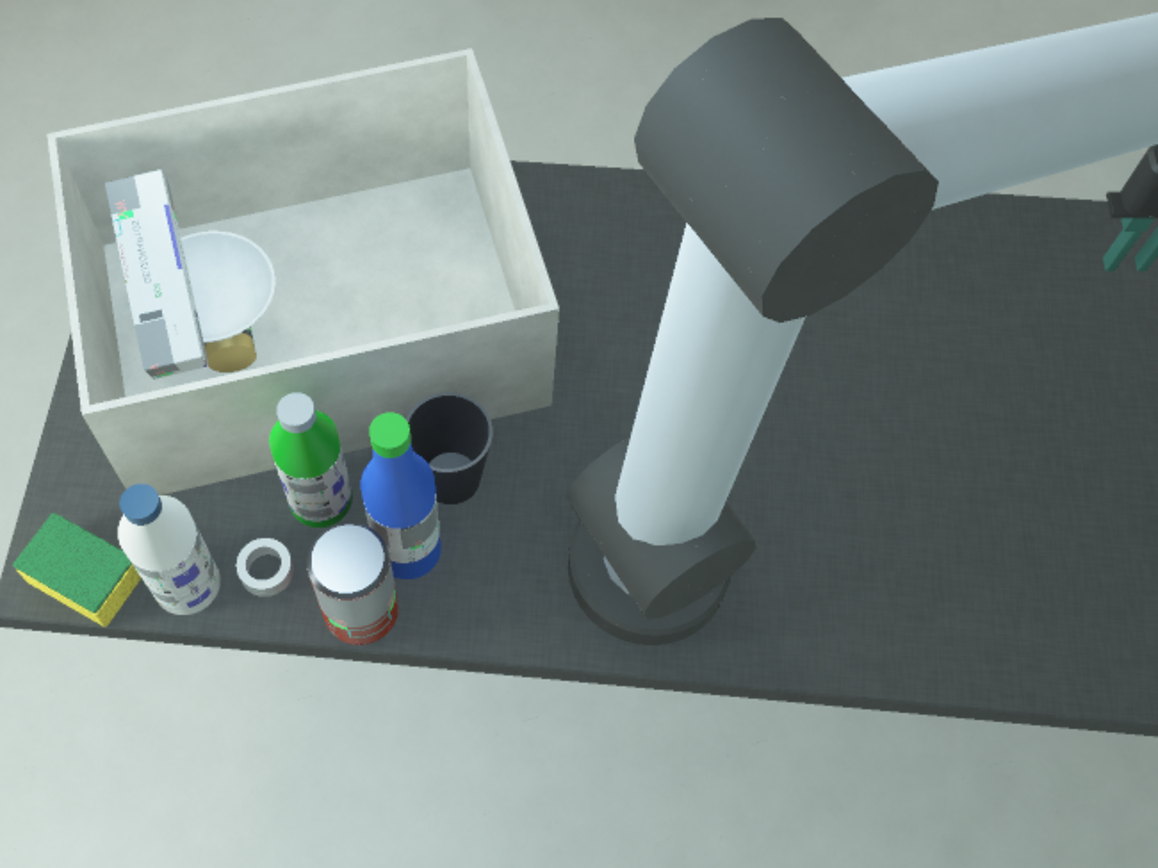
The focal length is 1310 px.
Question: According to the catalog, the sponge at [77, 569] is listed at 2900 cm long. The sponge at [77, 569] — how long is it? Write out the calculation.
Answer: 2900 cm can't be right, so I'll go by the picture.
Distance ≈ 114.6 cm
Edges: (30, 541), (126, 596)
Size in the image = √((126 − 30)² + (596 − 541)²) = 111 px
True size = distance × size in the image / focal length = 114.6 × 111 / 1310 = 9.7 cm
